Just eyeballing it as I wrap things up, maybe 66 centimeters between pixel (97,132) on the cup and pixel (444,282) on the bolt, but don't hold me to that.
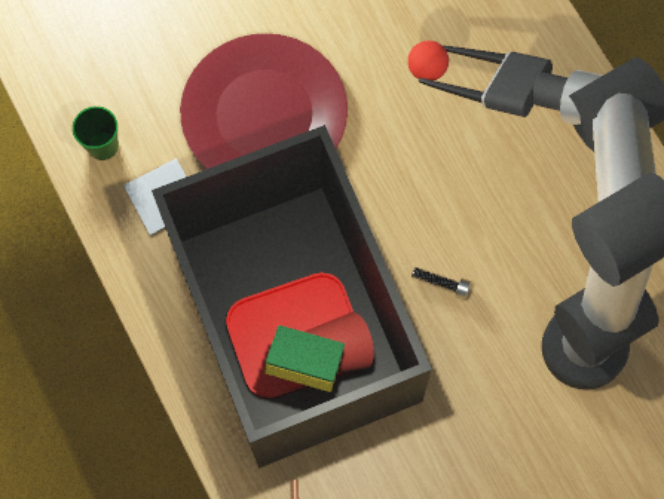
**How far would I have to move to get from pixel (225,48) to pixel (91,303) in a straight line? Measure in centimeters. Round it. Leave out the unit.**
74

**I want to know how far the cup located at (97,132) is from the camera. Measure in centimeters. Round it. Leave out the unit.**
221

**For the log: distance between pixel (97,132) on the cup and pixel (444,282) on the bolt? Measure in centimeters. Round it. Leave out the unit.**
59

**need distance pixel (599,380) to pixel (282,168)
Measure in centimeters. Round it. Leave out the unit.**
56

